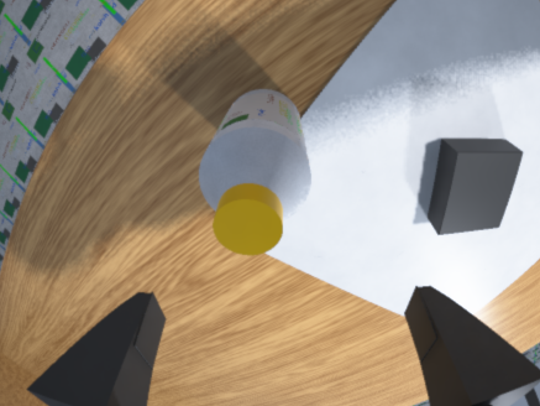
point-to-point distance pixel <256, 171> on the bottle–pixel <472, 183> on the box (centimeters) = 20.7
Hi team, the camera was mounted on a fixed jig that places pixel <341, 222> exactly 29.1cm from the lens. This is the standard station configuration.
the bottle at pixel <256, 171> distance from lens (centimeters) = 13.4
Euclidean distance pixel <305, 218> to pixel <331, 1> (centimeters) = 19.5
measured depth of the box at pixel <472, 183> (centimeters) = 22.5
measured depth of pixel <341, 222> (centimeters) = 29.1
